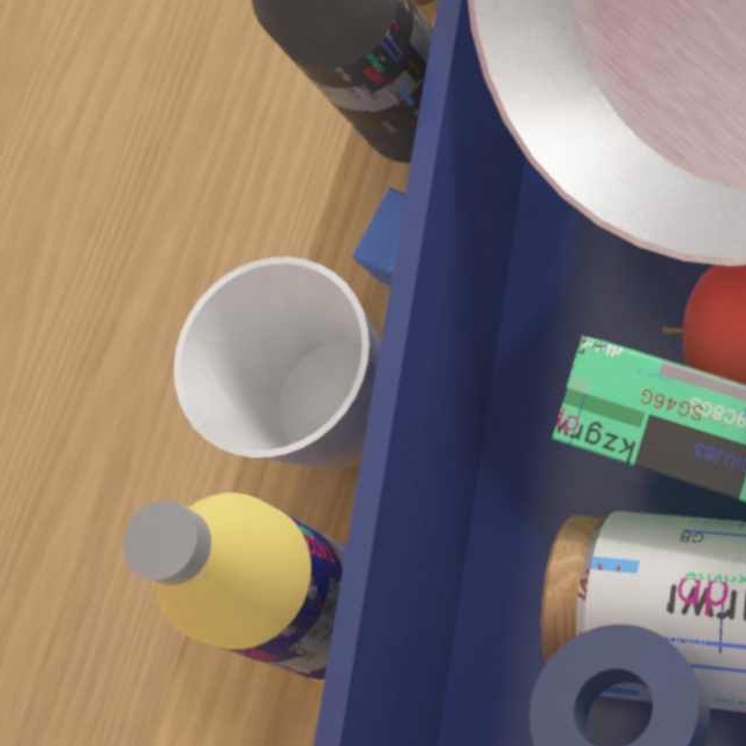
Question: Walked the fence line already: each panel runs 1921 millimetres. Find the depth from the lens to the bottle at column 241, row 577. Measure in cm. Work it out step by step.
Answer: Actual size ≈ 5.9 cm
Opposite edges: (211, 645), (260, 500)
Apparent size = √((260 - 211)² + (645 - 500)²) = 153 px
Focal length ≈ 1990 px
Distance = focal length · actual size / apparent size = 1990 · 5.9 / 153 = 76.7 cm
